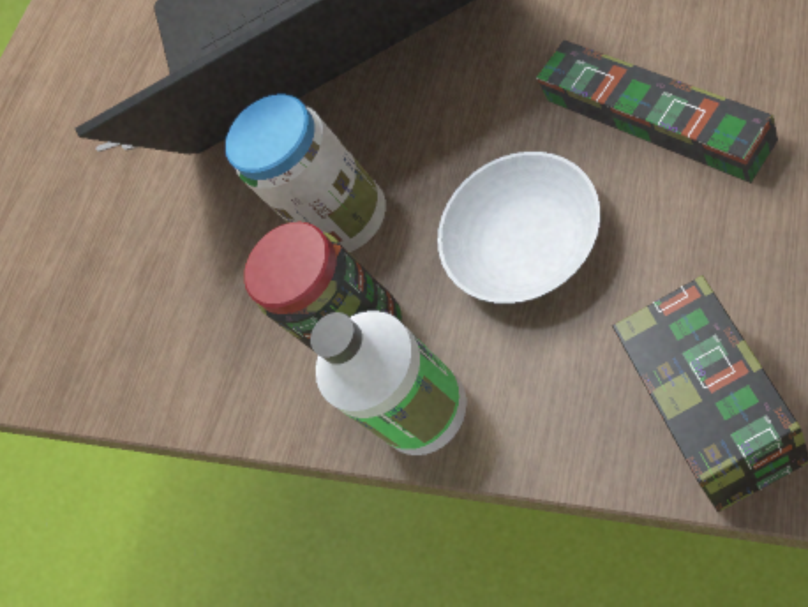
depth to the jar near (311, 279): 68.3 cm
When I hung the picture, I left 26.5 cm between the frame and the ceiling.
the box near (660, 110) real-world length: 19.8 cm
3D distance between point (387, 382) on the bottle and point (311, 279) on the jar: 9.3 cm
